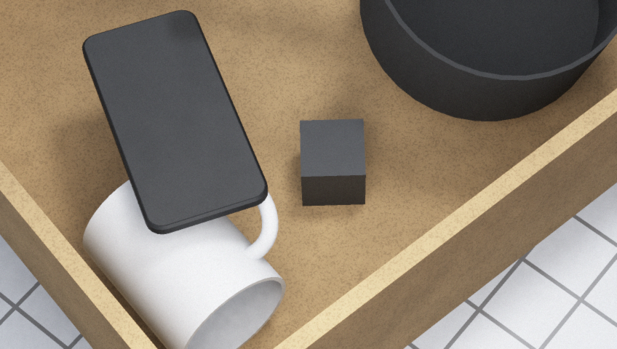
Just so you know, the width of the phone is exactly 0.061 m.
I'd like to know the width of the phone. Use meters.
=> 0.061
